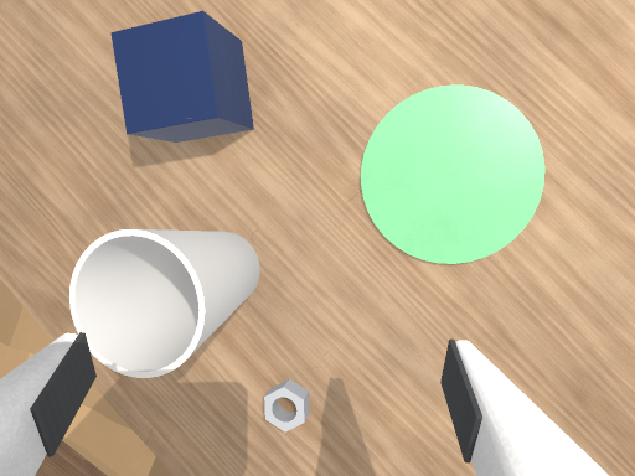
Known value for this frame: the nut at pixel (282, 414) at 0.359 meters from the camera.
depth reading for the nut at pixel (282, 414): 0.359 meters
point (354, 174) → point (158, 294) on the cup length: 0.156 meters
